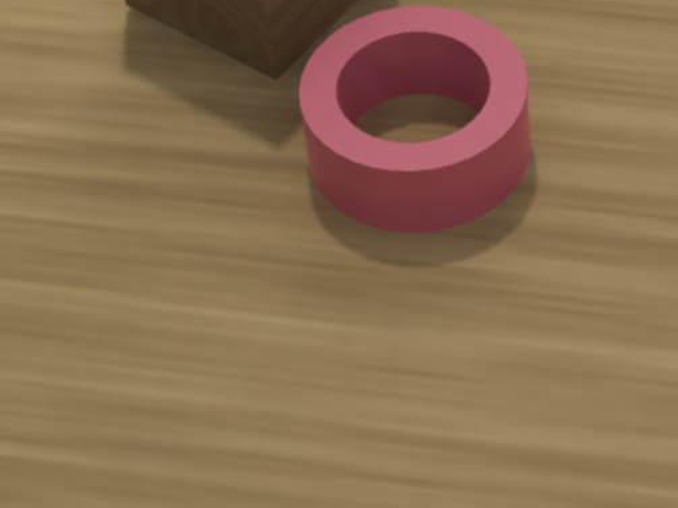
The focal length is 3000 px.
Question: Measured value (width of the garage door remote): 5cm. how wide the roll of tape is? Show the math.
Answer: Depth ≈ 61.4 cm
Edges: (303, 125), (528, 113)
Size in pixels = √((528 - 303)² + (125 - 113)²) = 225 px
True size = depth · size in pixels / focal length = 61.4 · 225 / 3000 = 4.6 cm
